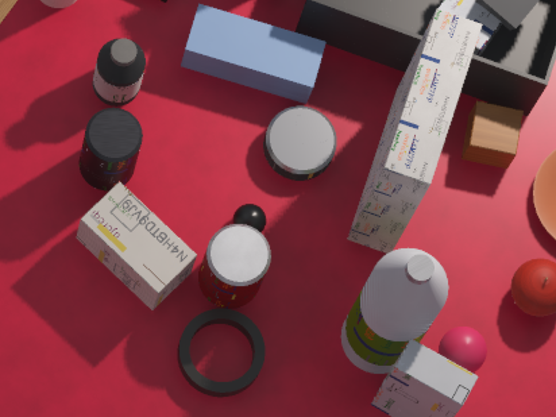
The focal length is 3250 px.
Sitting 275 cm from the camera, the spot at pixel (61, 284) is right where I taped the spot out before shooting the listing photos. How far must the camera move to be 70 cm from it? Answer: 205 cm.
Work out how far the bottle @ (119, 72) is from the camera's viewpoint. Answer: 273 cm.
